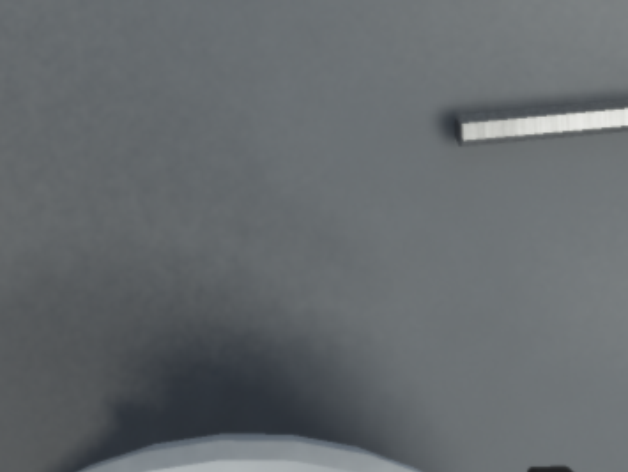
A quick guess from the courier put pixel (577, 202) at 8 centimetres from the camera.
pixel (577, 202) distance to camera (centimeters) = 17
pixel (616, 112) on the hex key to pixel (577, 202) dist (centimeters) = 2
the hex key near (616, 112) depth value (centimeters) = 16
